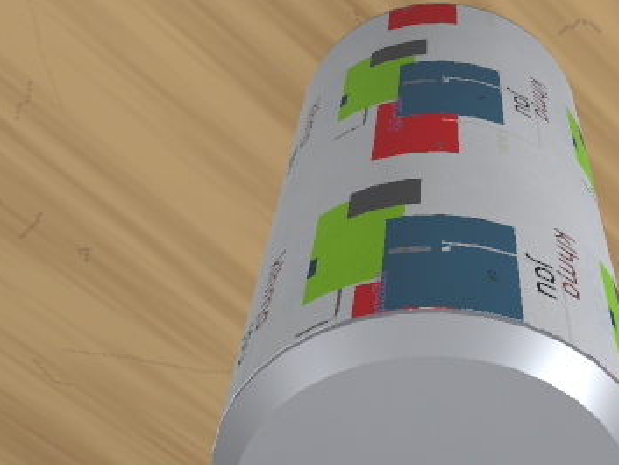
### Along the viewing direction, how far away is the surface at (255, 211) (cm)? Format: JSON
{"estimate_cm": 27.7}

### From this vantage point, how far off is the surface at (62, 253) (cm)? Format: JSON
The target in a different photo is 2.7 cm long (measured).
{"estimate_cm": 29.1}

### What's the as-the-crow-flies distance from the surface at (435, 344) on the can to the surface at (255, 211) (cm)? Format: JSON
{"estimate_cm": 14.1}

